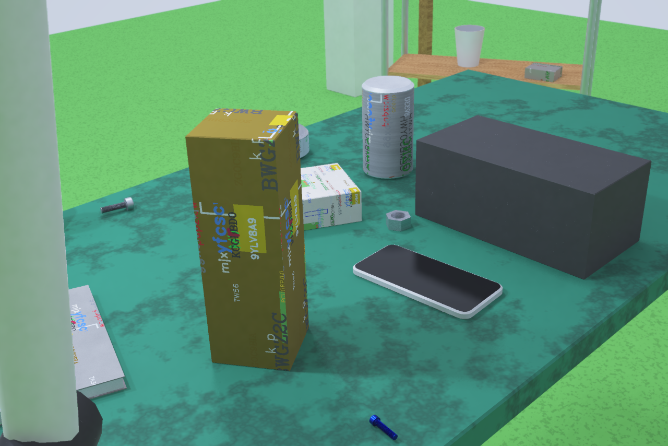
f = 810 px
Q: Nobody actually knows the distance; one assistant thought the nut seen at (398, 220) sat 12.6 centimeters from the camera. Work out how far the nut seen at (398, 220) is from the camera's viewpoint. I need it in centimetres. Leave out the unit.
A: 91.2
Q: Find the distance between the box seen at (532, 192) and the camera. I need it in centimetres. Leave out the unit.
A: 82
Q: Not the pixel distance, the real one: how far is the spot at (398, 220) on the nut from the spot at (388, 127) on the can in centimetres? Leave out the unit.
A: 15.5
